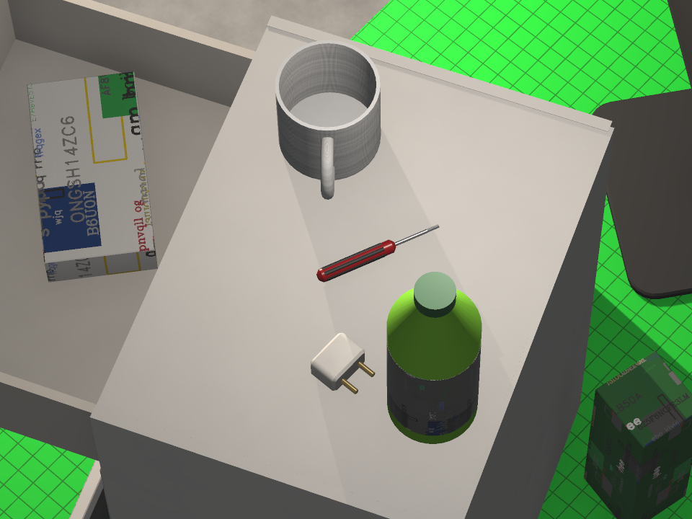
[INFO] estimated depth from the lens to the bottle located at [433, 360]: 7.2 feet
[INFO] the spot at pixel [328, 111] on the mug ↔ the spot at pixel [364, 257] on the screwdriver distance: 0.5 feet
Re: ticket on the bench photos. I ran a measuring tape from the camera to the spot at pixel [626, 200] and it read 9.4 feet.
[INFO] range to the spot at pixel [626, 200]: 9.4 feet
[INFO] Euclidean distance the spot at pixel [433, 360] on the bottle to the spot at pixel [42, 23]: 1.8 feet
